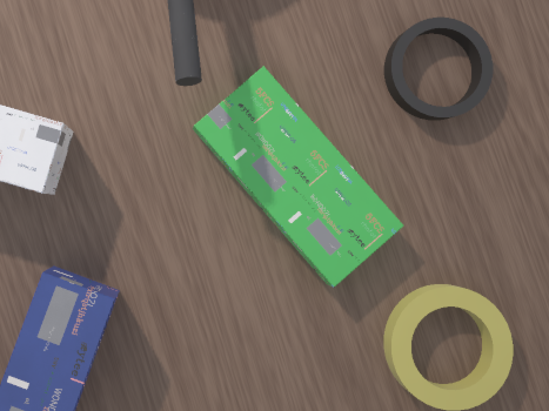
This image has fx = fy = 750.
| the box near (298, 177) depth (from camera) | 71.1 cm. |
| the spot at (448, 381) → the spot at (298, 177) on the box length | 24.4 cm. |
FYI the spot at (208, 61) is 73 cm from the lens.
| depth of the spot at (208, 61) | 73 cm. |
